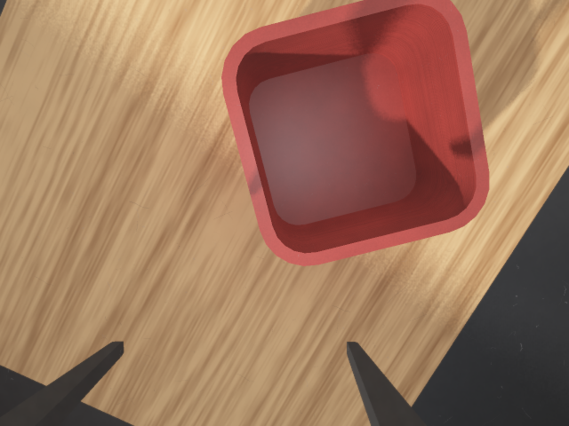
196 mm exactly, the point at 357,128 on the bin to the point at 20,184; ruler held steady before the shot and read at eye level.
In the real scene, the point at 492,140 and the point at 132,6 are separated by 214 mm, point to point.
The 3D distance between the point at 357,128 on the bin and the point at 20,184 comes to 196 mm.
